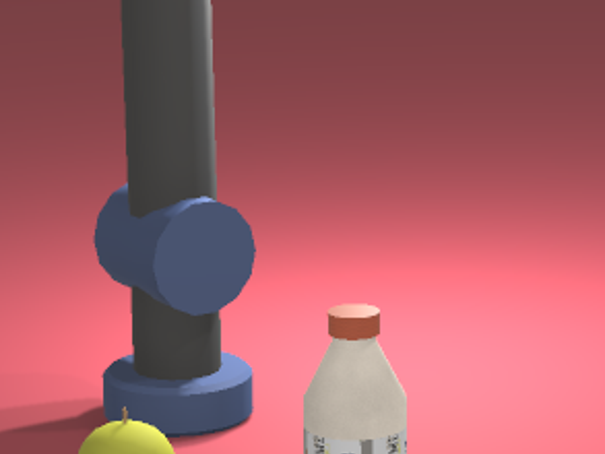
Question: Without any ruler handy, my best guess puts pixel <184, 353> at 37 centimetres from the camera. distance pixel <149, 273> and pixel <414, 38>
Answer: 146 centimetres

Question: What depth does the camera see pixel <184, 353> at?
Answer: 208 centimetres

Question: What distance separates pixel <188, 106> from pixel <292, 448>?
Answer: 24 centimetres

